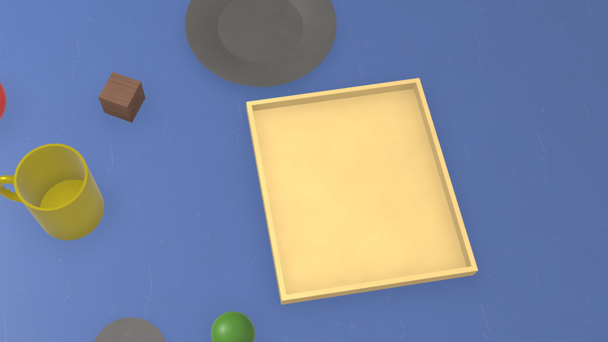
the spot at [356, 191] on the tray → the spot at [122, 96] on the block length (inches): 13
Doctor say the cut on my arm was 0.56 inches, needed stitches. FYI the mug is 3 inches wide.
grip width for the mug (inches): 3
